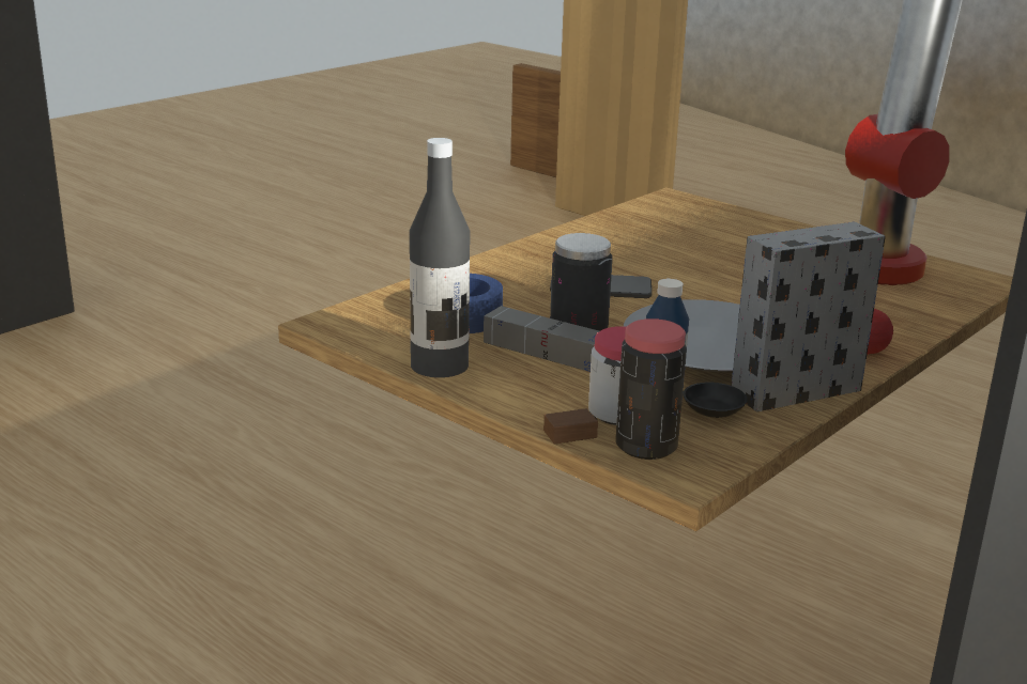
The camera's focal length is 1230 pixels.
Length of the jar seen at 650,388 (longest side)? 16 cm
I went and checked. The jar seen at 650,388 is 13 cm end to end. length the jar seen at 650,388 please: 13 cm
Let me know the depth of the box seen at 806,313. 122 cm
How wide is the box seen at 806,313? 14 cm
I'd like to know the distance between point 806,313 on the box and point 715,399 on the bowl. 13 cm
